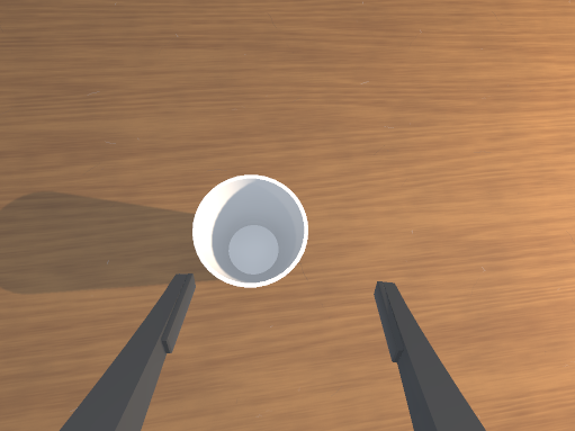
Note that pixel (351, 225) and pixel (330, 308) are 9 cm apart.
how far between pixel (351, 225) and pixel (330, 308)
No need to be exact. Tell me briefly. Taking depth into account, pixel (351, 225) and pixel (330, 308) are 9 cm apart.
